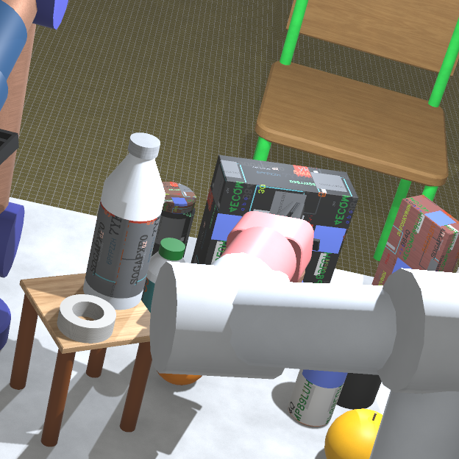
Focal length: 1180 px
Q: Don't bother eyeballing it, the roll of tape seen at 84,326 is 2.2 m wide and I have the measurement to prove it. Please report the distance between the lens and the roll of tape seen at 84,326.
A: ~45.3 inches
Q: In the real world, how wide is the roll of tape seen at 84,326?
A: Roughly 2.2 inches. The 2.2 m figure must have the wrong number or unit.
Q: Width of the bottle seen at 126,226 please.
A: ~2.4 inches
